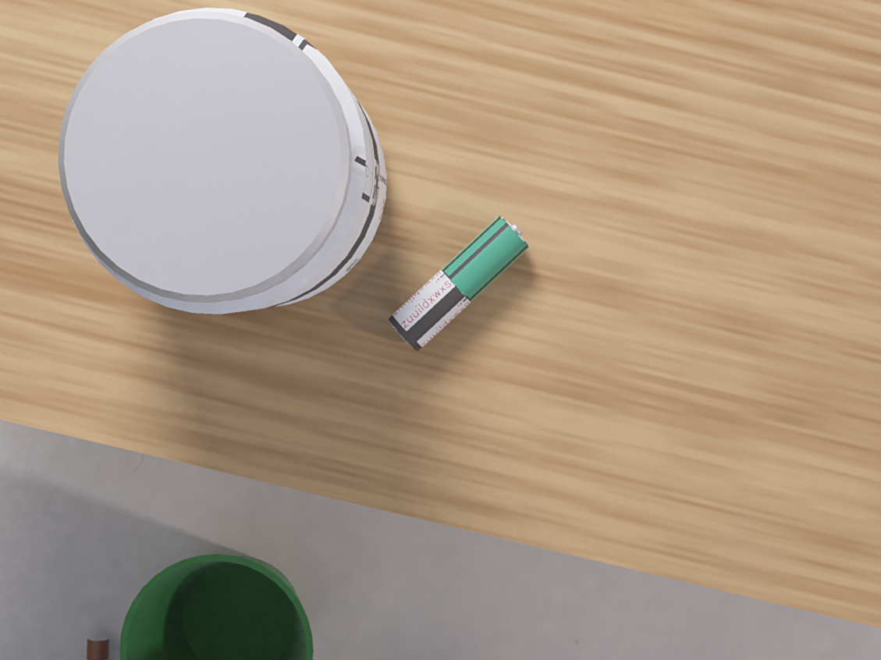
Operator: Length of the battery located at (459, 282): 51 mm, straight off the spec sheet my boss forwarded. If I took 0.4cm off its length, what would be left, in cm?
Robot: 4.7cm
